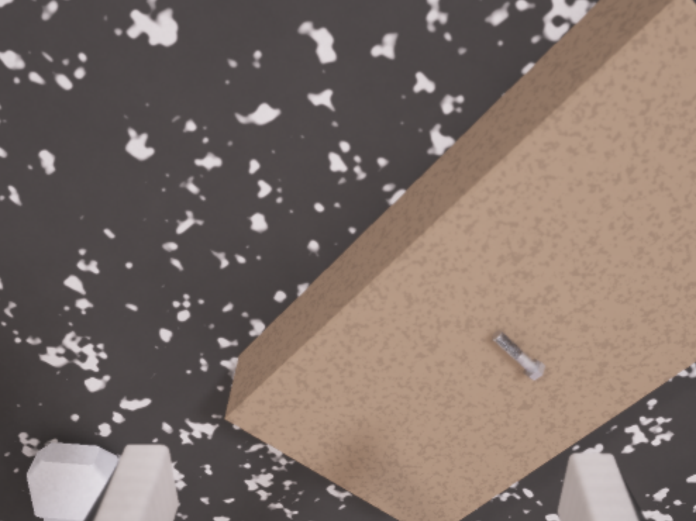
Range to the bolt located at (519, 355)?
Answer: 17.4 cm
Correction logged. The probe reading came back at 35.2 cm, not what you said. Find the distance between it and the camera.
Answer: 35.2 cm
